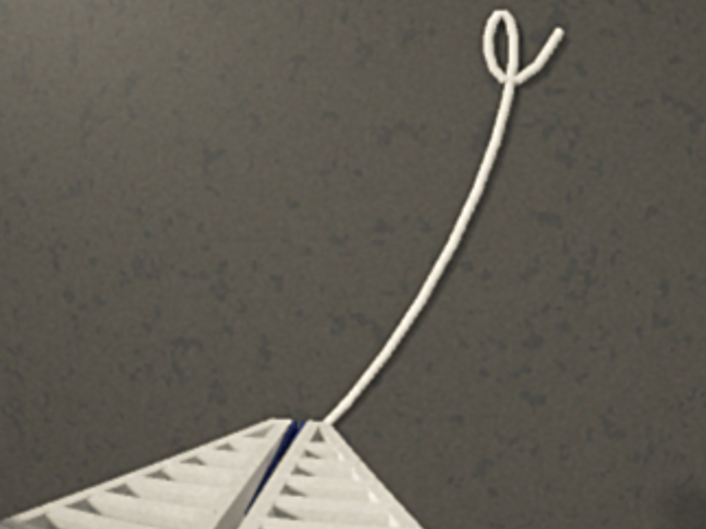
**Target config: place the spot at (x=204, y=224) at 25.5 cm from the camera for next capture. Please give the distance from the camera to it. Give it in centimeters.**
20.9 cm

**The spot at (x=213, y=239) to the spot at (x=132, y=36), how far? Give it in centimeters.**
9.6 cm

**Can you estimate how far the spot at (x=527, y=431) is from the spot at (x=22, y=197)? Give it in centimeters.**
25.8 cm

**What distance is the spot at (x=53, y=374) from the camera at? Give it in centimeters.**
23.9 cm

